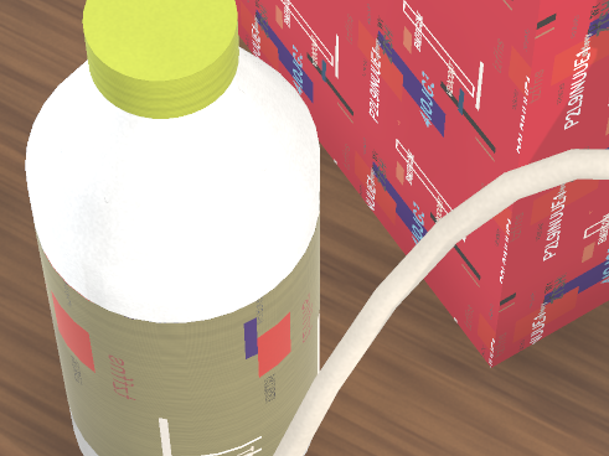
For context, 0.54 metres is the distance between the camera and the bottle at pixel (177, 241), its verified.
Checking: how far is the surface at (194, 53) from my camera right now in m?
0.51 metres from the camera.
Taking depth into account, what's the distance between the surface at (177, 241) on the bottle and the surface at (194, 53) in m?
It comes to 0.05 metres.
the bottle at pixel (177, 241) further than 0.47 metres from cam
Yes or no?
yes
